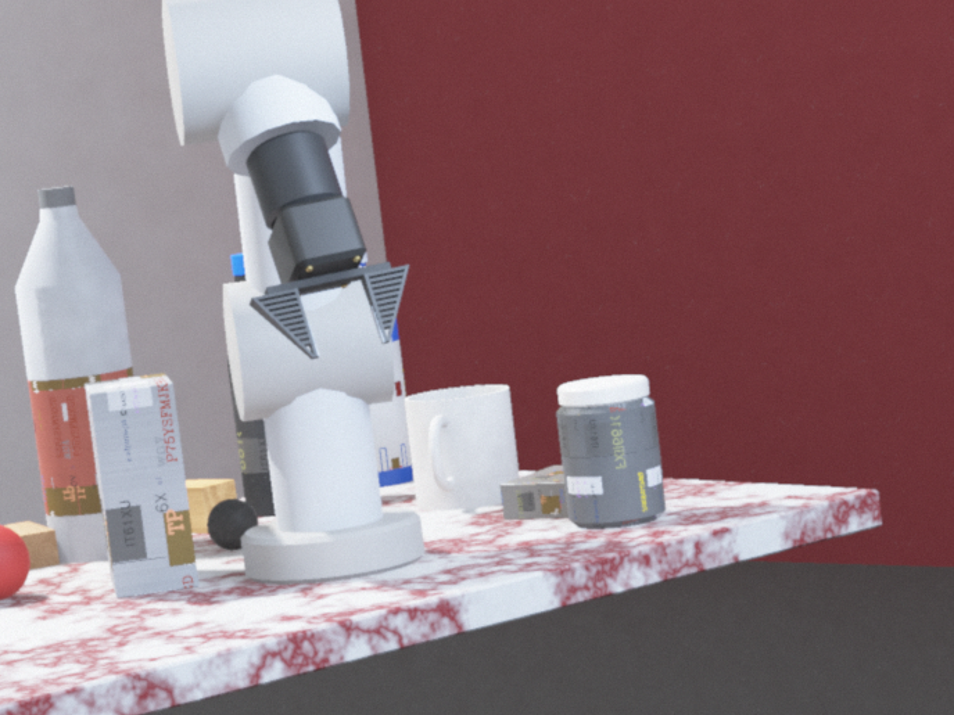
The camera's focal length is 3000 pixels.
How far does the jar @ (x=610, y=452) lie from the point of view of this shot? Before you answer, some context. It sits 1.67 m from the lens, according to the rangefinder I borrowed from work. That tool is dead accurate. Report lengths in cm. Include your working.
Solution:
Depth = 167.0 cm (as stated)
There's nothing to calculate: the depth is 167.0 cm.
